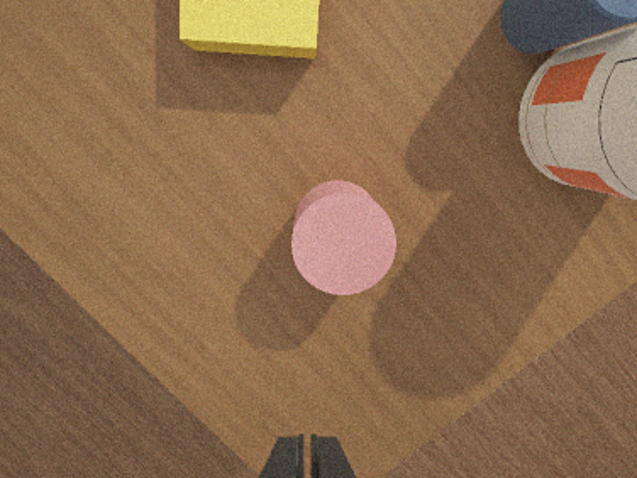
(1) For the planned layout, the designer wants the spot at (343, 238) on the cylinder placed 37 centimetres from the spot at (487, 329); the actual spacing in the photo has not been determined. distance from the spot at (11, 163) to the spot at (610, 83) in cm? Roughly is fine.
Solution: 25 centimetres
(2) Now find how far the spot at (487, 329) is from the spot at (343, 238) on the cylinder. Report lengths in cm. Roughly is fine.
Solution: 11 centimetres
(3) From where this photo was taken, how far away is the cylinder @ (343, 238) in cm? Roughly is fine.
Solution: 21 centimetres
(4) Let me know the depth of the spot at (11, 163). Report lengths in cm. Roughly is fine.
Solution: 25 centimetres
